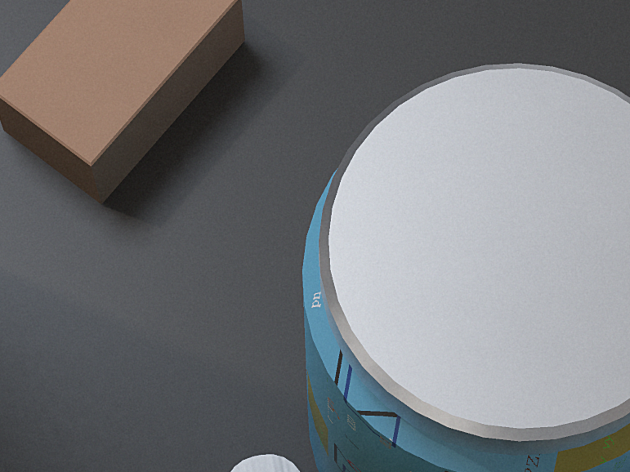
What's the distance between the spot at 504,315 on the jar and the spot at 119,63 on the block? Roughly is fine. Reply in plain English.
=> Roughly 17 centimeters in a straight line.
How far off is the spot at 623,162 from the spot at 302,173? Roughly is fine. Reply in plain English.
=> It's about 15 centimeters.
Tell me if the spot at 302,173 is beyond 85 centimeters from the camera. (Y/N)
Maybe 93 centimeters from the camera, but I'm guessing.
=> N
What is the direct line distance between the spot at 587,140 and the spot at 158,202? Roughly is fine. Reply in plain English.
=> They're about 17 centimeters apart.
